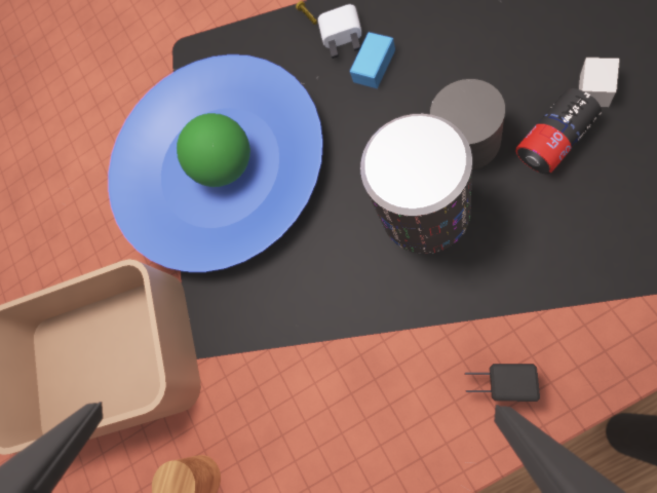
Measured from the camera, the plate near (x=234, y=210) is 51 cm away.
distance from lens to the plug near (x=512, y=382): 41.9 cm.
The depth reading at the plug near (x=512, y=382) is 41.9 cm.
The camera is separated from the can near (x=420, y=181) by 38.3 cm.
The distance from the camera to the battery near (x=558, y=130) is 45.3 cm.
